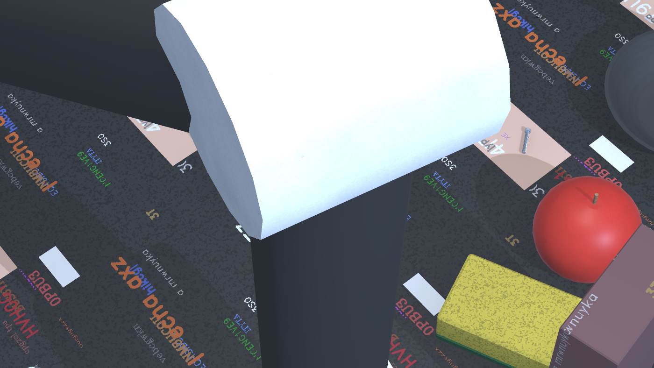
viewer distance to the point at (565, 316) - 876 millimeters
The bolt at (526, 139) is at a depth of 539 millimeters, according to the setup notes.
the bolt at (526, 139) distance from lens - 539 millimeters
